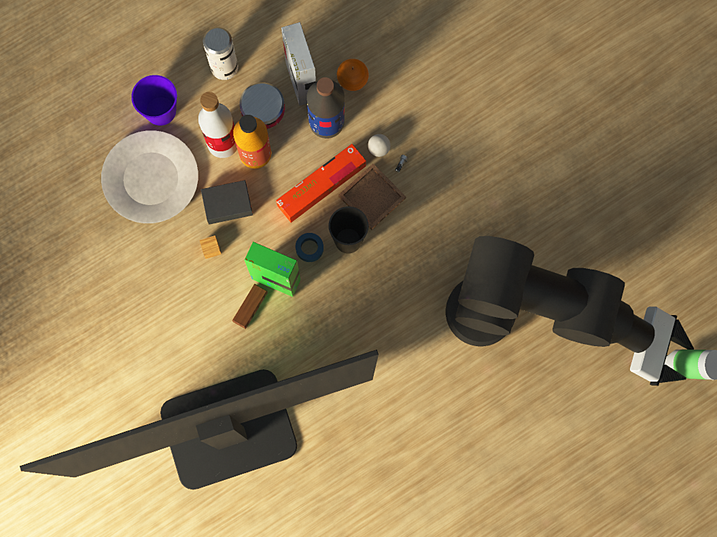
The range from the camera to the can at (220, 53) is 2.06 m.
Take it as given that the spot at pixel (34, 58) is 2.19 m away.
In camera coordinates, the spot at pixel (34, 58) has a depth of 2.19 m.
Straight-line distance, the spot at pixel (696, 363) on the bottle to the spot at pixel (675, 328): 0.07 m.
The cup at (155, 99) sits 2.17 m from the camera.
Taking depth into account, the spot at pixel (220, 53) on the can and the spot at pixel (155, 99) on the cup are 0.19 m apart.
